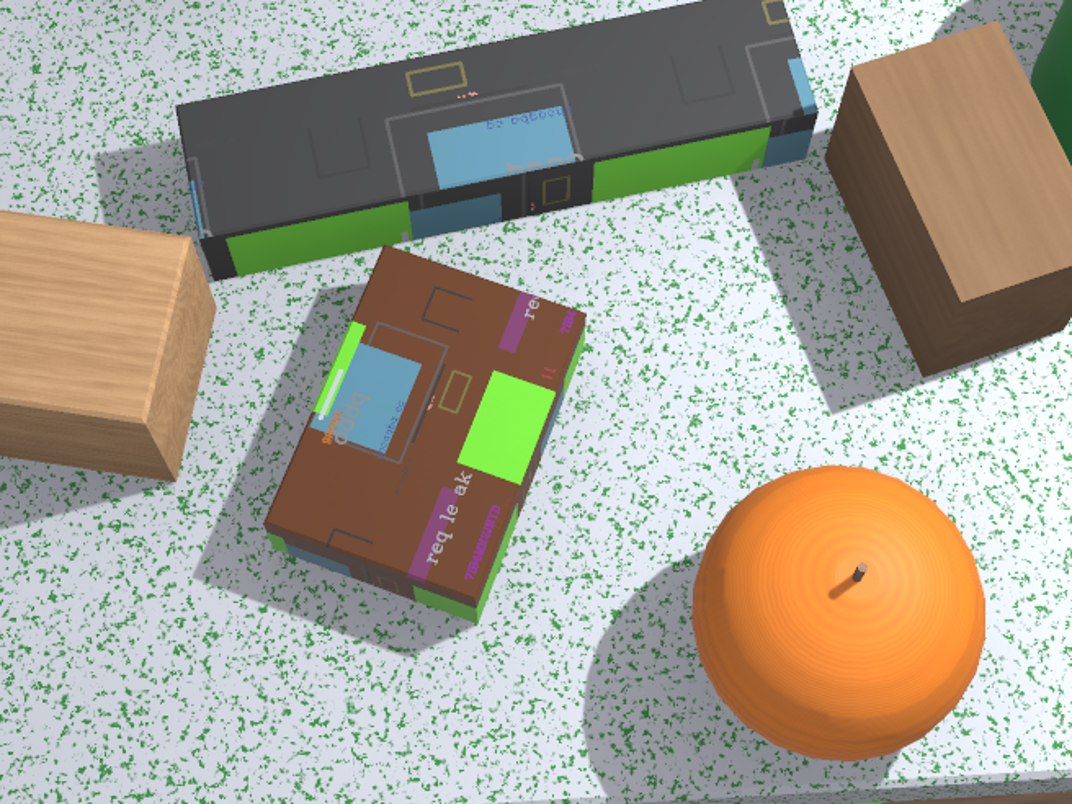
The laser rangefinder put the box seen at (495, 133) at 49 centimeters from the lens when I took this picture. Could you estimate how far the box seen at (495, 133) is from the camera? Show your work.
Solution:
Distance from the camera: about 49.0 cm (given)
No estimate is needed, so the answer is 49.0 cm.
